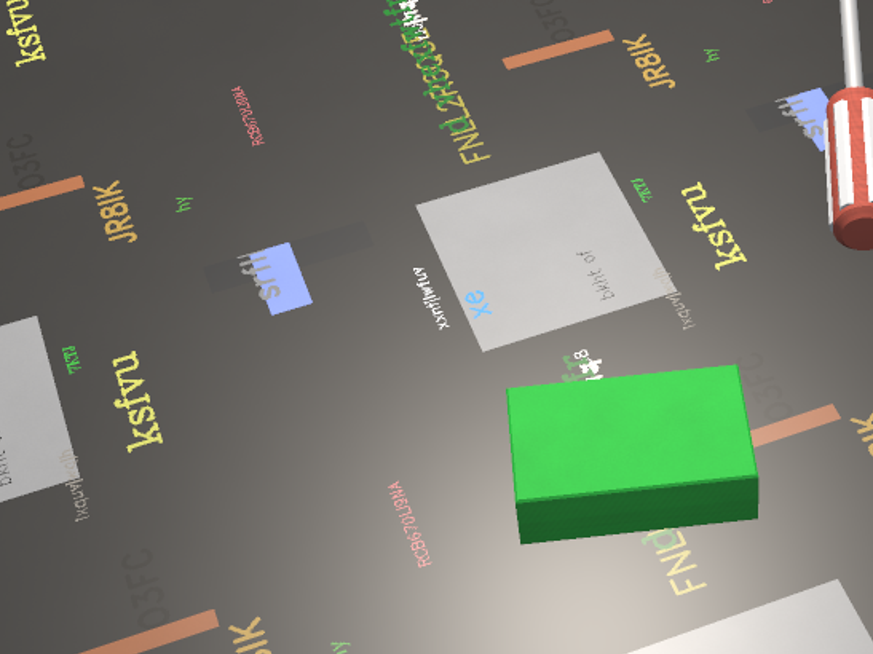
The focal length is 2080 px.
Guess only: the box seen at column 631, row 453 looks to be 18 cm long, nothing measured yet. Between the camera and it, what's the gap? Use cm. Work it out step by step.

Physical span ≈ 7.7 cm
Edge pixels: (513, 466), (751, 441)
Span in the image = √((751 − 513)² + (466 − 441)²) = 239 px
Distance = focal length × physical span / span in the image = 2080 × 7.7 / 239 = 67.0 cm
